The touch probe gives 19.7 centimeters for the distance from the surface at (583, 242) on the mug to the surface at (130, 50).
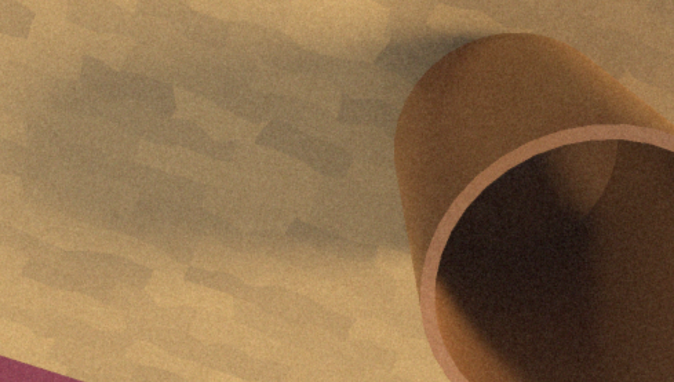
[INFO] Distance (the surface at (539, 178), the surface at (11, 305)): 23.7 centimeters
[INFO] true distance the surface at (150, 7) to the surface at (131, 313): 13.5 centimeters
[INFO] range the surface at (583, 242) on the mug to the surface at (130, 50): 19.7 centimeters
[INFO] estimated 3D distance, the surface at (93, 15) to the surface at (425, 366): 20.8 centimeters
